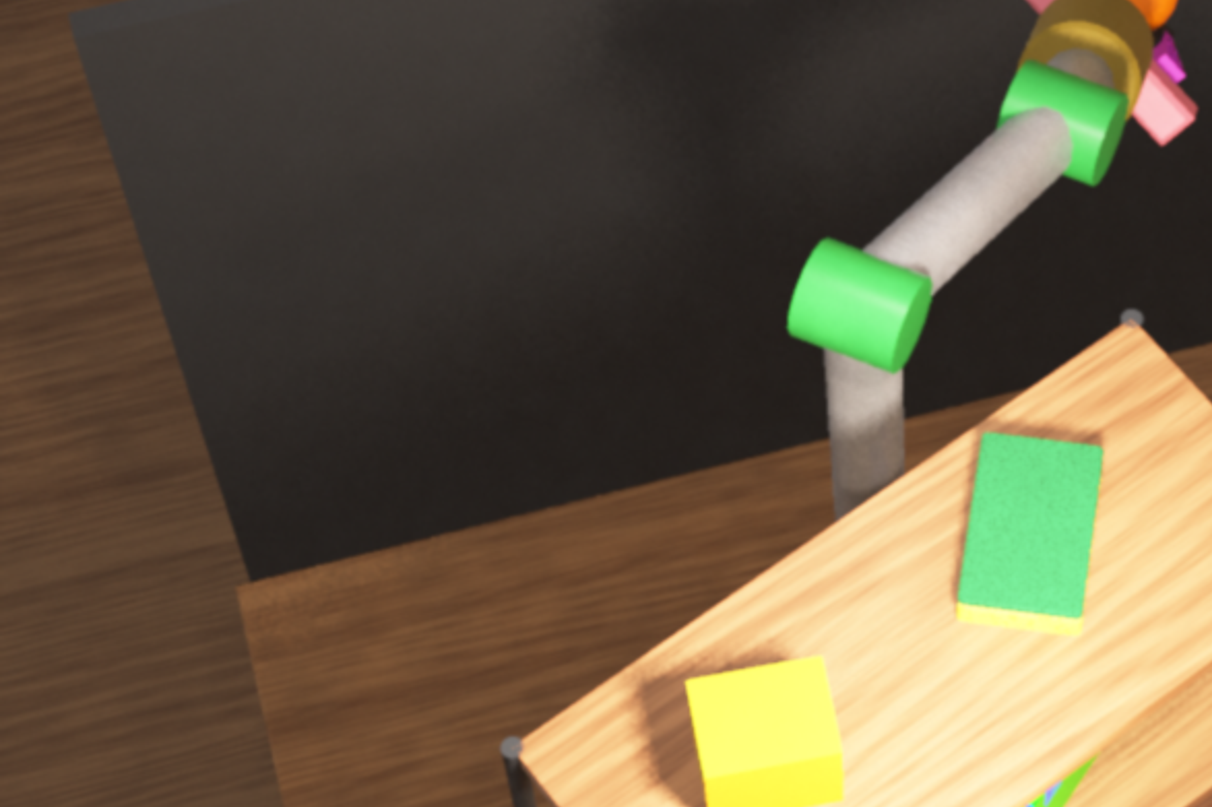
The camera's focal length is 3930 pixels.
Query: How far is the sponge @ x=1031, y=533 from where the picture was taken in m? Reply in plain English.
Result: The depth is 2 m.
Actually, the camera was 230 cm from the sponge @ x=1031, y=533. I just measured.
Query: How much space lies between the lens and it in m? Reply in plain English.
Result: The stated value is 2.3 m.
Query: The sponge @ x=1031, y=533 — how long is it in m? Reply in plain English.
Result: 0.12 m end to end.
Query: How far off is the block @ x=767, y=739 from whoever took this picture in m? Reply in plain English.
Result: Depth: 2.19 m.
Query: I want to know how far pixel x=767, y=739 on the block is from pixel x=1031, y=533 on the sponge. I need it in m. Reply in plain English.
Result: It comes to 0.21 m.
